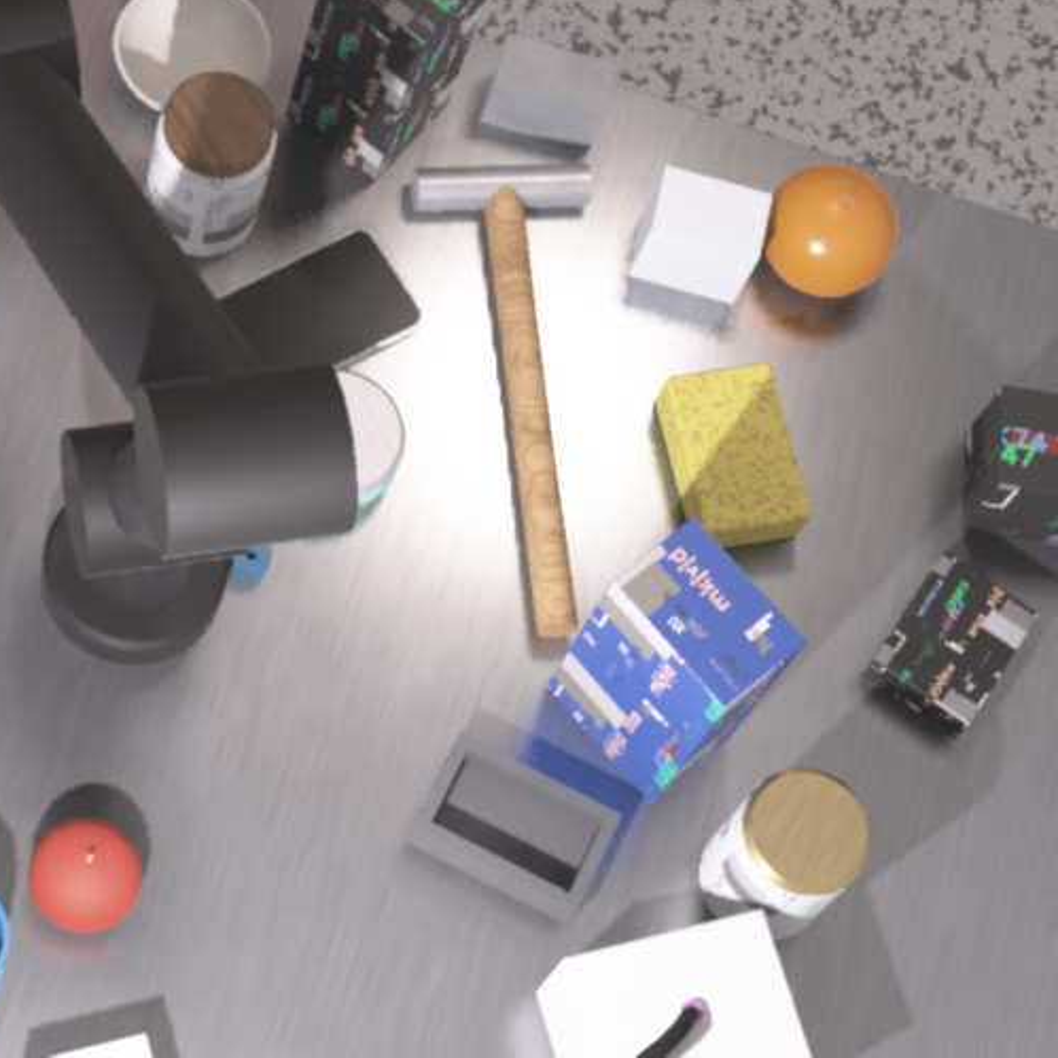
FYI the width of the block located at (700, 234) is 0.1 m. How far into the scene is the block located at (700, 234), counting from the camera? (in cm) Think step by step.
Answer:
True size = 10.0 cm (from the question)
Endpoints: (641, 218), (760, 251)
Size in pixels = √((760 − 641)² + (251 − 218)²) = 123 px
Focal length ≈ 3520 px
Depth = focal length × true size / size in pixels = 3520 × 10.0 / 123 = 286.2 cm
